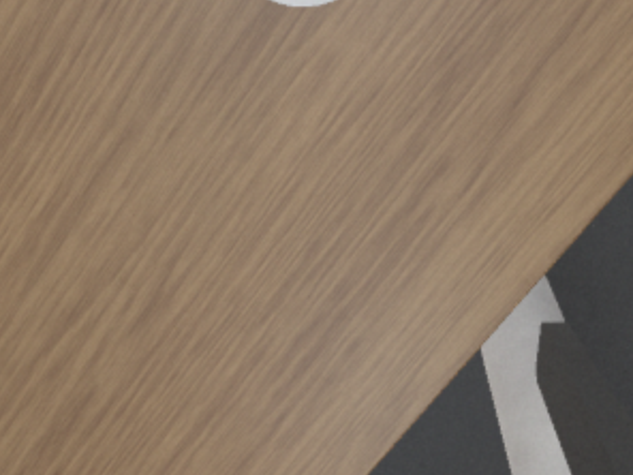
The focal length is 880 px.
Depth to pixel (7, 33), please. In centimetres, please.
41.9 cm
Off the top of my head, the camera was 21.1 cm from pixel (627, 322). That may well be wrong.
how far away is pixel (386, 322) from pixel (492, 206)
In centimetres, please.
8.6 cm
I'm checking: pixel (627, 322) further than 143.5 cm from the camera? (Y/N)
N
